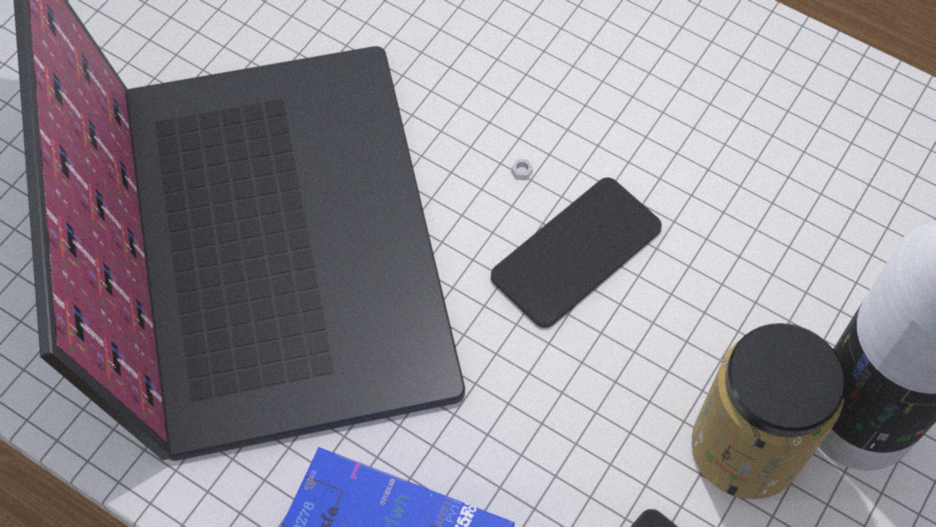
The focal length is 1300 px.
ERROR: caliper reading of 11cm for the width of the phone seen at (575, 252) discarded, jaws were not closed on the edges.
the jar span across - 8cm.
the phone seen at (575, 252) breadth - 7cm.
